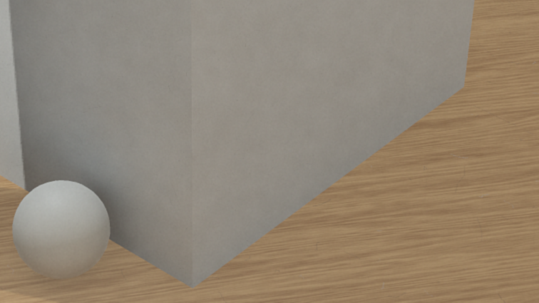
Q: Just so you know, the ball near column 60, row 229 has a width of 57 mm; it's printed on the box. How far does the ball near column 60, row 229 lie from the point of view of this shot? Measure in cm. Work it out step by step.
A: Actual span = 5.7 cm (your figure)
Edge pixels: (26, 195), (95, 264)
Span in the image = √((95 − 26)² + (264 − 195)²) = 98 px
Focal length ≈ 1220 px
Distance = focal length × actual span ÷ span in the image = 1220 × 5.7 ÷ 98 = 71.0 cm
